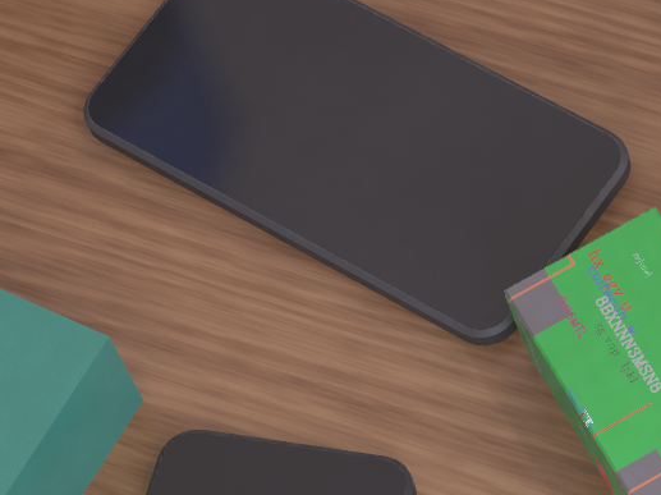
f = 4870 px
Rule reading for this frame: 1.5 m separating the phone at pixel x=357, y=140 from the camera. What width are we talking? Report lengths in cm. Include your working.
Depth ≈ 150.0 cm (your figure)
Edge pixels: (296, 249), (415, 31)
Apparent size = √((415 − 296)² + (249 − 31)²) = 248 px
Real size = depth × apparent size / focal length = 150.0 × 248 / 4870 = 7.6 cm
